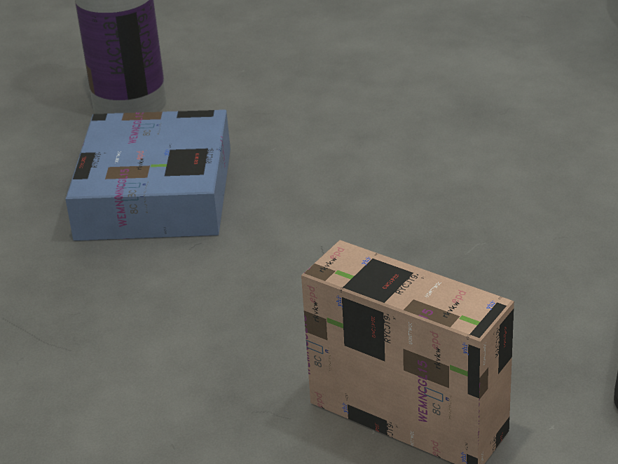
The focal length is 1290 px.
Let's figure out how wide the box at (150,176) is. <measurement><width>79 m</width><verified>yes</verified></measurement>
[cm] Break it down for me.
79 m can't be right, so I'll go by the picture.
Distance ≈ 67.3 cm
Edges: (72, 177), (226, 172)
Apparent size = √((226 - 72)² + (177 - 172)²) = 154 px
Physical size = distance × apparent size / focal length = 67.3 × 154 / 1290 = 8.0 cm
